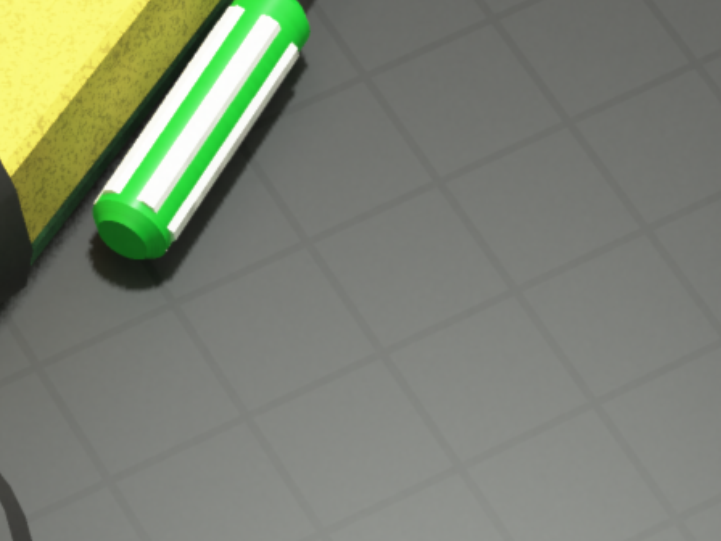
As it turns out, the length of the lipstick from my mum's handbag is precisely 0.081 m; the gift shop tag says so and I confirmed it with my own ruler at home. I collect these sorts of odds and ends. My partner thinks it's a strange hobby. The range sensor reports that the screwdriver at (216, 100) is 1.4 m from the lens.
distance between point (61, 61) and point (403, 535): 0.16 m
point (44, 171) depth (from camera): 1.37 m
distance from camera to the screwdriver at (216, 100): 1.4 m
